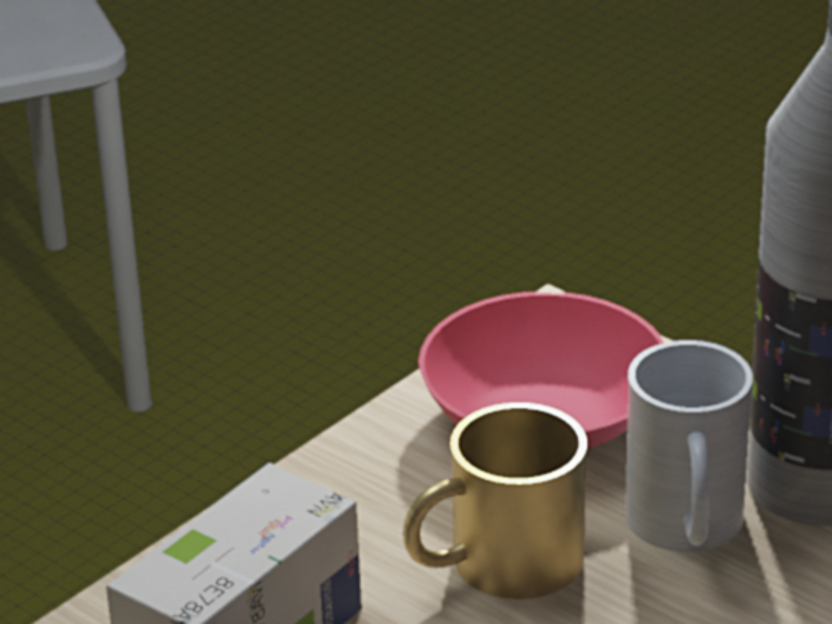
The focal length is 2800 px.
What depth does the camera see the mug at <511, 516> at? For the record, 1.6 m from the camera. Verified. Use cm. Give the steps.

Depth ≈ 160.0 cm, as given
So the depth is 160.0 cm.
